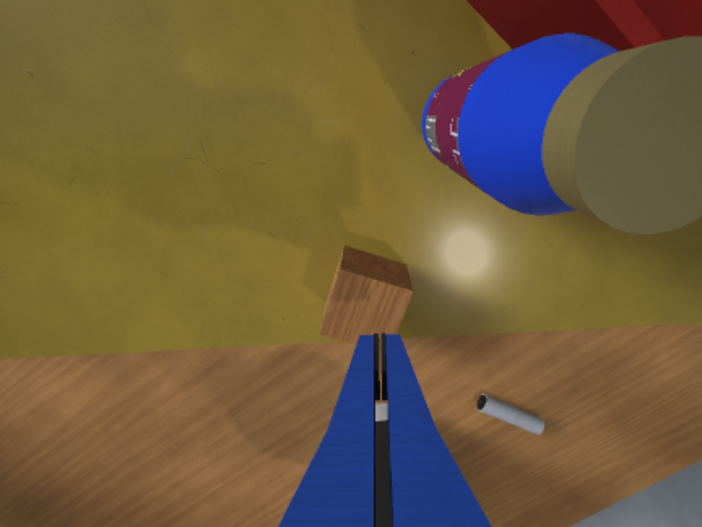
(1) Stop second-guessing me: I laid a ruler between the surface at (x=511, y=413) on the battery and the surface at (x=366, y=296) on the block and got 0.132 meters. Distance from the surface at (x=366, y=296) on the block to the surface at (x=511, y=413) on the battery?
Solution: 0.132 meters
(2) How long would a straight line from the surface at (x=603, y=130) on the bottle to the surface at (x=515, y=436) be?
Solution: I get 0.252 meters.
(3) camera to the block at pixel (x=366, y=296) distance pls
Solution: The camera is 0.188 meters from the block at pixel (x=366, y=296).
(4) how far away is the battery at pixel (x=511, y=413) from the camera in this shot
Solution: It's 0.241 meters away.
